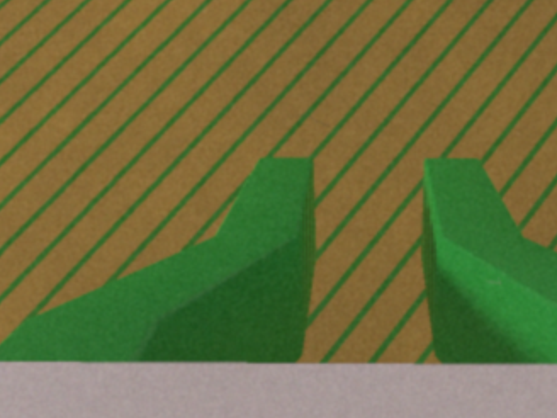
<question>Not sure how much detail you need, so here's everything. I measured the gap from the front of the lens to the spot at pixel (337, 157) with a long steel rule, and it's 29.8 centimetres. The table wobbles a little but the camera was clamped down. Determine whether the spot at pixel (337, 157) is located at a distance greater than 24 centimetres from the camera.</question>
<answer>yes</answer>
